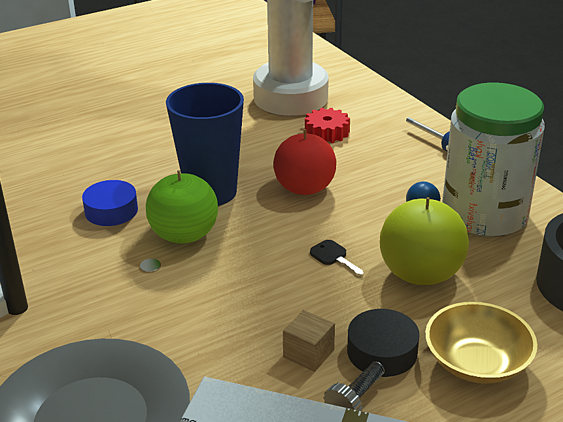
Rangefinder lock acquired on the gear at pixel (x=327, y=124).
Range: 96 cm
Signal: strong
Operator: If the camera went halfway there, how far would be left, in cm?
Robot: 48
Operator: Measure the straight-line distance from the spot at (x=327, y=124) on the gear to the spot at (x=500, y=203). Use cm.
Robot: 23.7
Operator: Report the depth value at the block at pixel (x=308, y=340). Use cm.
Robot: 67
